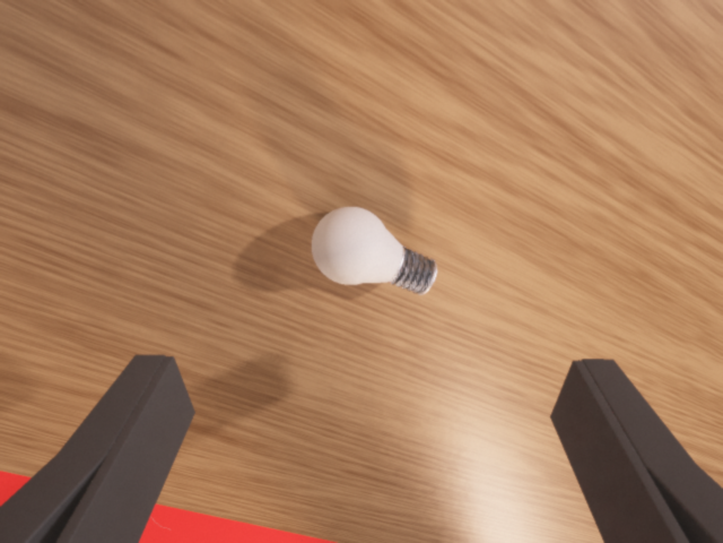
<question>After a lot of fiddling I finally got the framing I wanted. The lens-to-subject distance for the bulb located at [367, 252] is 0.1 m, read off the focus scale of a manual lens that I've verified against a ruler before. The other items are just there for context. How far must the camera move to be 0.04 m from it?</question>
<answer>0.06 m.</answer>
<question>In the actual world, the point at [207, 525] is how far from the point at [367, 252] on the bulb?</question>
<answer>About 0.189 m.</answer>
